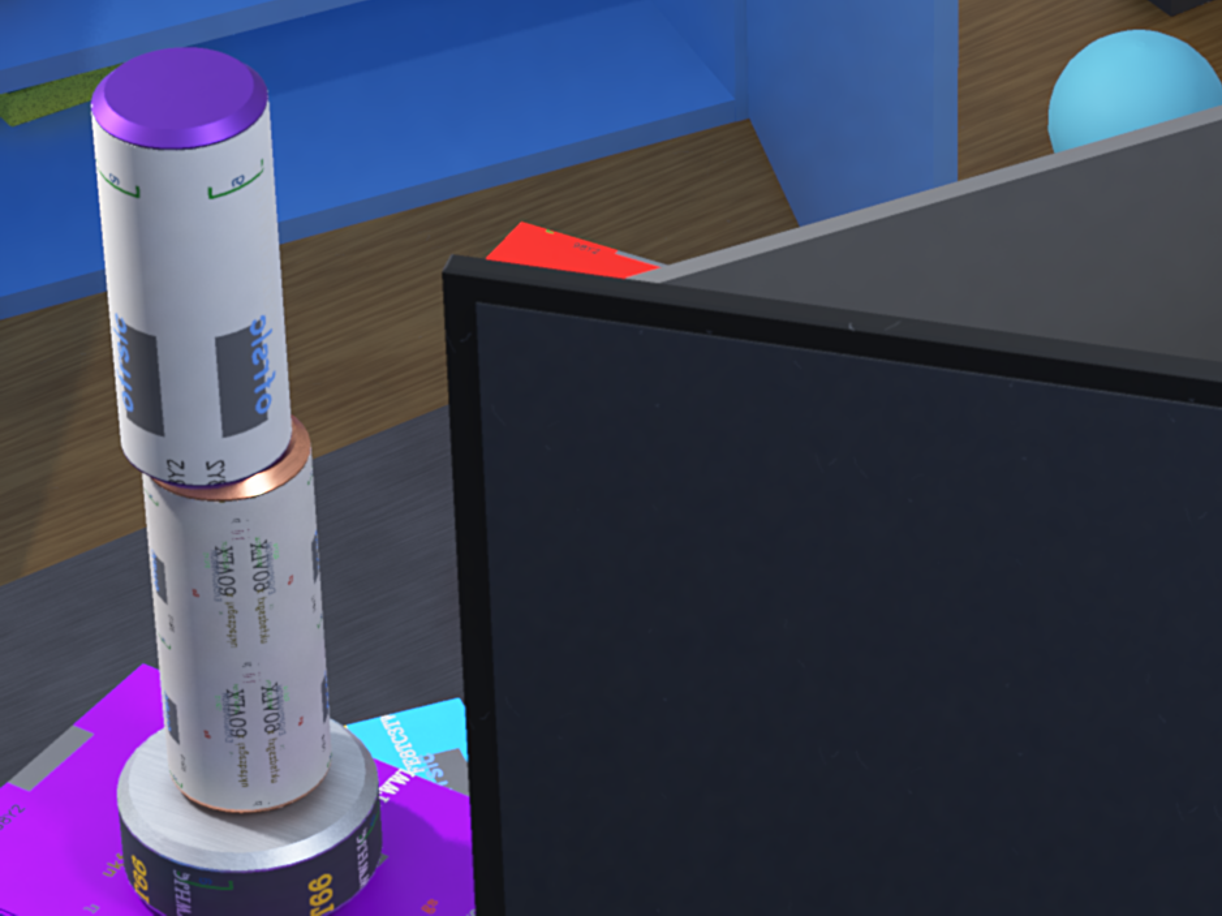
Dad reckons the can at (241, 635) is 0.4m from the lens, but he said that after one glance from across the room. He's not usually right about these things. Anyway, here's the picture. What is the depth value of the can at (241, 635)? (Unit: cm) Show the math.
Real size ≈ 5.2 cm
Opposite edges: (156, 624), (321, 609)
Size in pixels = √((321 − 156)² + (624 − 609)²) = 166 px
Focal length ≈ 6400 px
Distance = focal length × real size ÷ size in pixels = 6400 × 5.2 ÷ 166 = 200.5 cm
